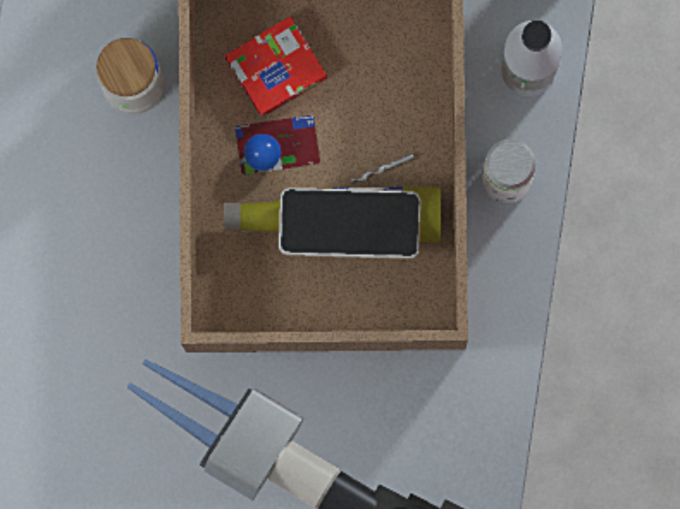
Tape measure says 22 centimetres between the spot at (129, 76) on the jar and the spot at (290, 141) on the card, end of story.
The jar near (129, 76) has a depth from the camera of 418 centimetres.
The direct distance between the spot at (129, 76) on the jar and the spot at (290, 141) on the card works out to 22 centimetres.
